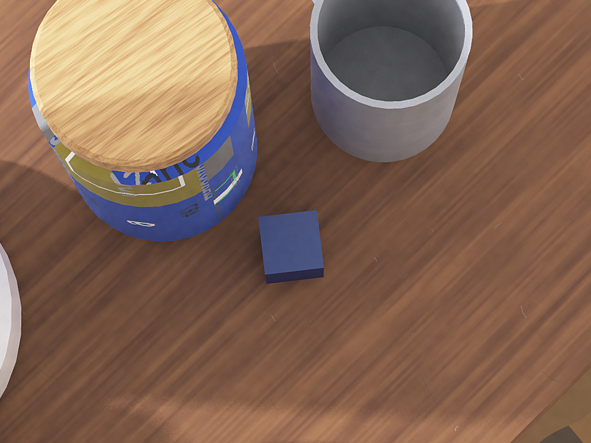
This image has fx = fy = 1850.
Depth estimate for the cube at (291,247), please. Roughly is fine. The depth is 0.81 m.
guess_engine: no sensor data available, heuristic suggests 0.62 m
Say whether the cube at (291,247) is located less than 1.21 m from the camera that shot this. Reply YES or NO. YES
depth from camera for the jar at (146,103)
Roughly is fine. Approximately 0.7 m.
